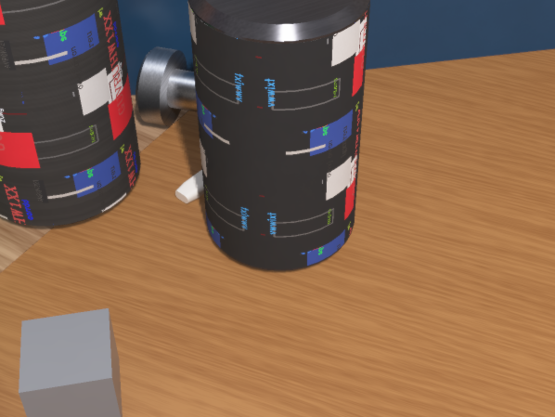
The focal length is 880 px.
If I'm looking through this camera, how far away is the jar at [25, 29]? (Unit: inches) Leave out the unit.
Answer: 12.5
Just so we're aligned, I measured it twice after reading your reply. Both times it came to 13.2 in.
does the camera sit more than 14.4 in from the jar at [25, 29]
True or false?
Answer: false
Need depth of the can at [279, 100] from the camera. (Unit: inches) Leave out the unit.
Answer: 12.8
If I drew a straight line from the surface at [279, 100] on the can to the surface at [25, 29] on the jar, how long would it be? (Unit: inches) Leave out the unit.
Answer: 4
